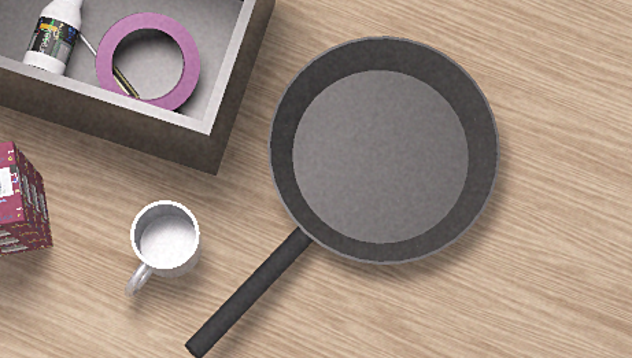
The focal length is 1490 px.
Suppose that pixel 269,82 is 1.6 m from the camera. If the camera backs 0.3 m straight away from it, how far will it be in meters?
1.9
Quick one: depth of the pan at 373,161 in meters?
1.6
